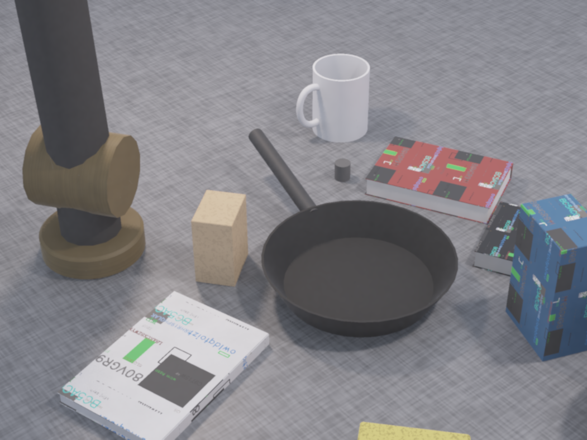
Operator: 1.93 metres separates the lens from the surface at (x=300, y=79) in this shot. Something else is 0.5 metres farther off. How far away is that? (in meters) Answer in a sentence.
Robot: It works out to 2.43 metres.
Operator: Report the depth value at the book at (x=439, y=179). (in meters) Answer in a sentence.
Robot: Measured from the camera, the book at (x=439, y=179) is 1.62 metres away.
